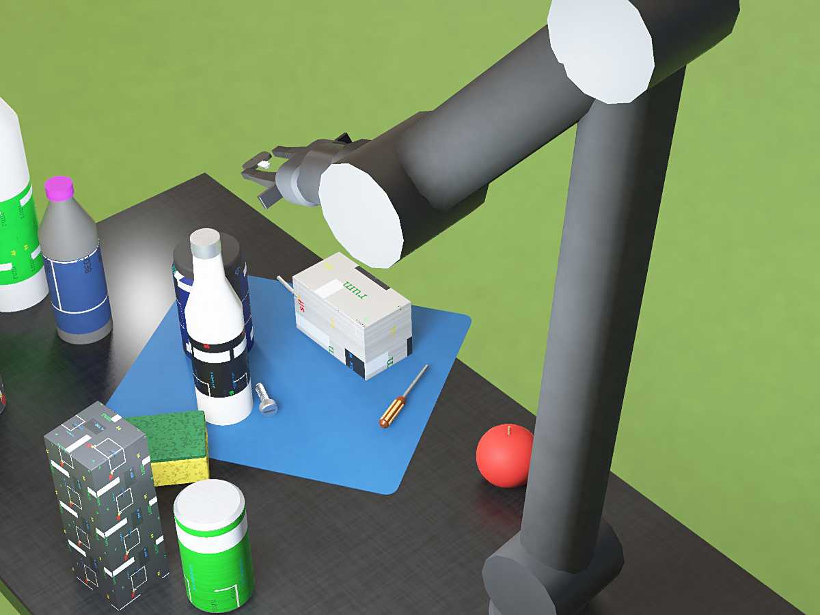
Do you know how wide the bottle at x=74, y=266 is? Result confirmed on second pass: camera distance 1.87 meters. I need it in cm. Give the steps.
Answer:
Depth ≈ 187.0 cm (from the question)
Edge pixels: (43, 265), (101, 254)
Size in pixels = √((101 - 43)² + (265 - 254)²) = 59 px
Focal length ≈ 1680 px
Physical size = depth · size in pixels / focal length = 187.0 · 59 / 1680 = 6.6 cm
